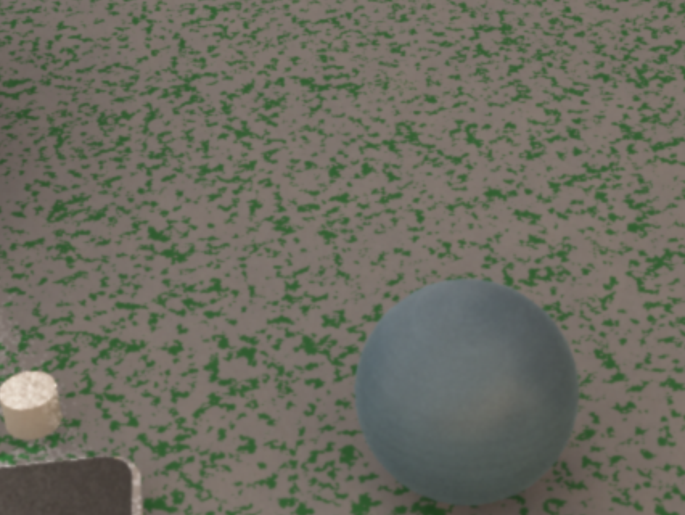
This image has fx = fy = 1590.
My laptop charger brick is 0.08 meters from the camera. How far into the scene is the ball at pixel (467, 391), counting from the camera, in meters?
0.376 meters

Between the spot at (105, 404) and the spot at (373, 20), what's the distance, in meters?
0.229 meters

